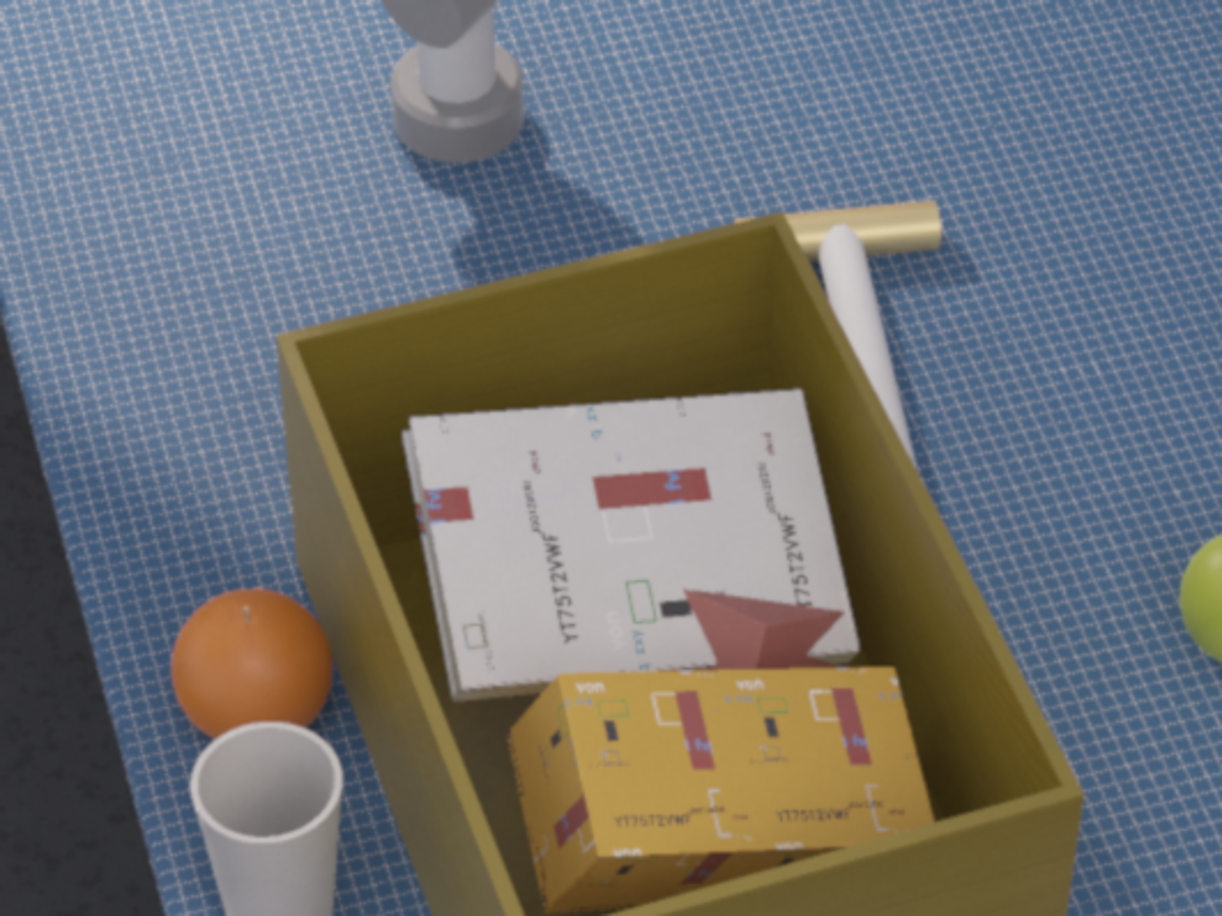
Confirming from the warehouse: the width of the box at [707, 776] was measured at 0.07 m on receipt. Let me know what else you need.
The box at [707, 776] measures 0.07 m across.
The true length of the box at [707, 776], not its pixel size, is 0.14 m.
